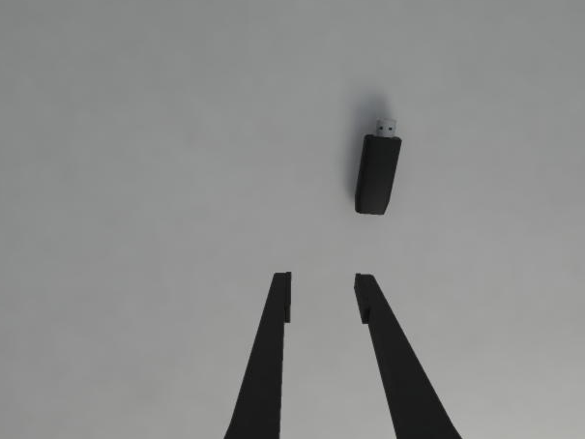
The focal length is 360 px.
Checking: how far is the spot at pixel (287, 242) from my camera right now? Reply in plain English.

Roughly 17 centimeters.

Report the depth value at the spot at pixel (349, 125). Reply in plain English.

About 14.6 centimeters from the camera.

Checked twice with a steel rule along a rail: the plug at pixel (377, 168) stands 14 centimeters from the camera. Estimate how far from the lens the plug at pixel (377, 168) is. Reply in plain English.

That's 14 centimeters.

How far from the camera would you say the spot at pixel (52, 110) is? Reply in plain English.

The camera is 13.7 centimeters from the spot at pixel (52, 110).

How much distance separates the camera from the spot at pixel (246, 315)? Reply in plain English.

The camera is 18.1 centimeters from the spot at pixel (246, 315).

